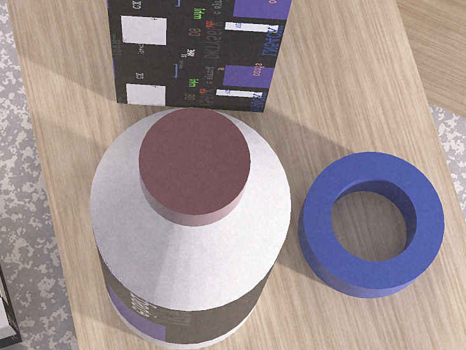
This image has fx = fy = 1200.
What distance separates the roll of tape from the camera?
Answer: The depth of the roll of tape is 45.4 centimeters.
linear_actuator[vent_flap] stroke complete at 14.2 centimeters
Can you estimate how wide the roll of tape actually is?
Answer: The roll of tape measures 5.5 centimeters across.
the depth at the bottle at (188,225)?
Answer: The camera sees the bottle at (188,225) at a depth of 32.8 centimeters.
